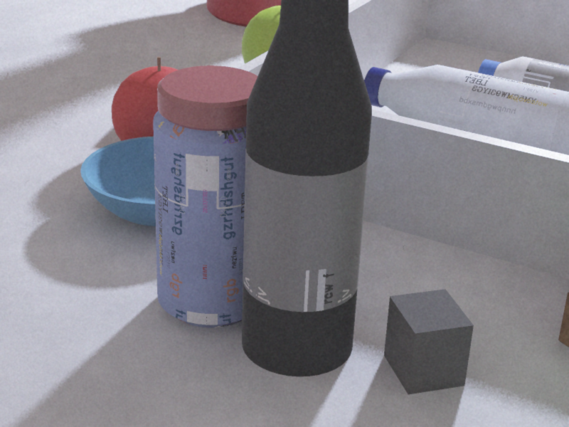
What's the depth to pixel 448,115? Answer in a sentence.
The depth of pixel 448,115 is 773 millimeters.

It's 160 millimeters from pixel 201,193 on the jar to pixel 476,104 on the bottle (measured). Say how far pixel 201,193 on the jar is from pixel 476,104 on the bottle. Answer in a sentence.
In the real scene, pixel 201,193 on the jar and pixel 476,104 on the bottle are separated by 160 millimeters, point to point.

